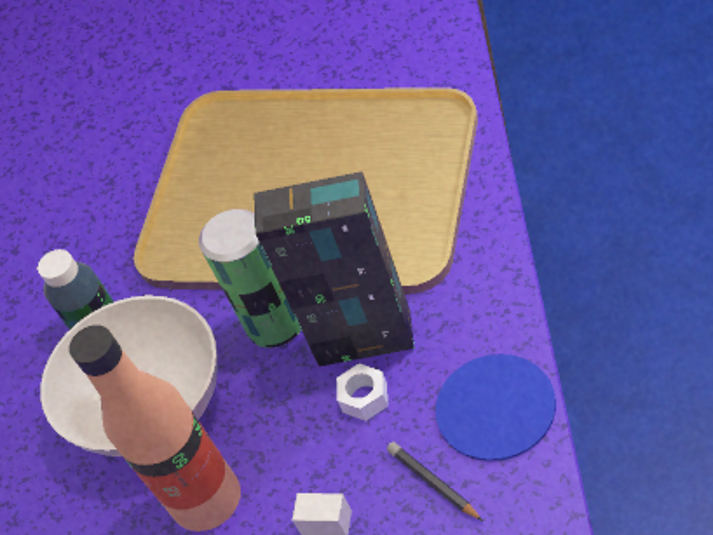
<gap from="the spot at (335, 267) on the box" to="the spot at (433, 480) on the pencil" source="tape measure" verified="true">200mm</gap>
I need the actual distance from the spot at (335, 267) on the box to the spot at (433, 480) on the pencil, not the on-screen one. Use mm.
200mm.
